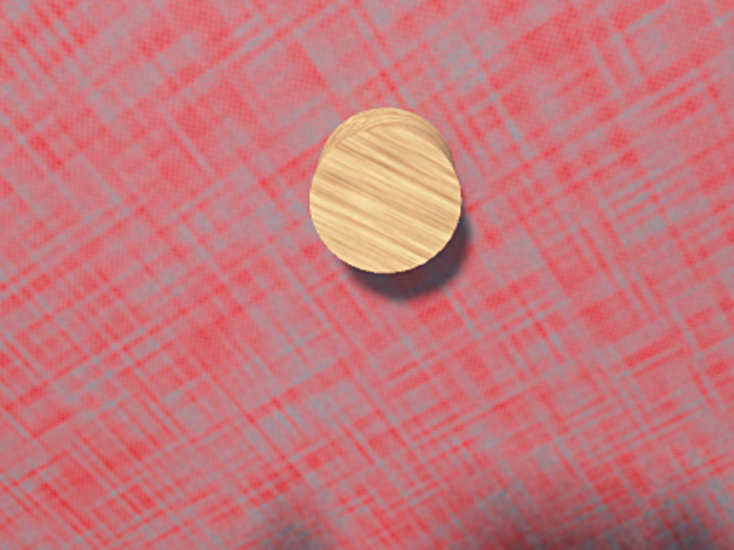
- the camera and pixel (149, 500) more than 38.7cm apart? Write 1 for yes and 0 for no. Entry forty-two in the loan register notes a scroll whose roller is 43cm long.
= 0.
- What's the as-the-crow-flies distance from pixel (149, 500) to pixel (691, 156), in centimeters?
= 18.3
